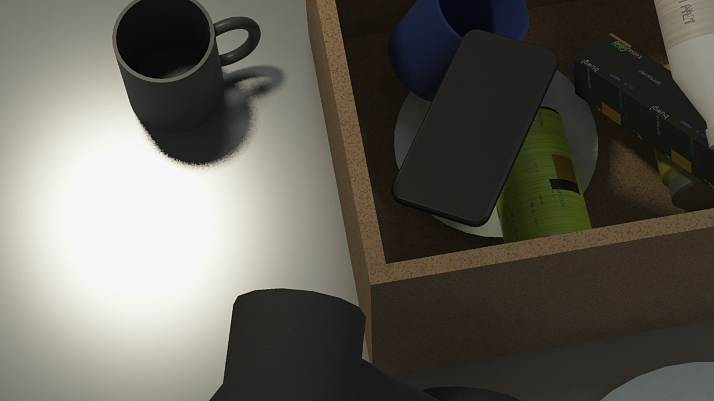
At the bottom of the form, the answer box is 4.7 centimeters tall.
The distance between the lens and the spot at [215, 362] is 145.4 centimeters.
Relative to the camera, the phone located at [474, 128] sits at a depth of 133.5 centimeters.
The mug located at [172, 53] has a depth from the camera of 154.8 centimeters.
